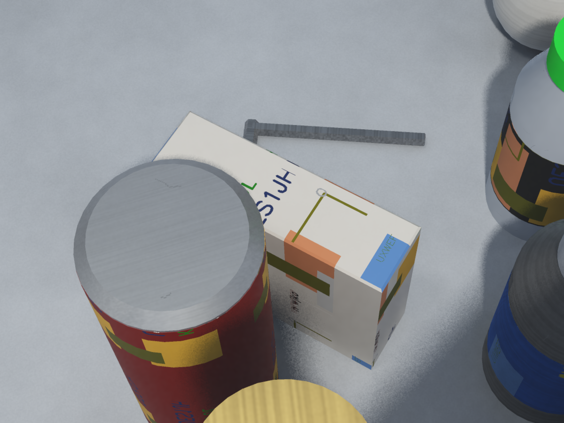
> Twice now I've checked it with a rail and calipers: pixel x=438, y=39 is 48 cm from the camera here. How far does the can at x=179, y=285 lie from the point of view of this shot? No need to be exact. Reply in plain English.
Depth: 28 cm.
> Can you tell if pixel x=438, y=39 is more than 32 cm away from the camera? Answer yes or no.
Yes
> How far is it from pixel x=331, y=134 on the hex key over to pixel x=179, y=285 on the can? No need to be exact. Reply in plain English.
I get 19 cm.
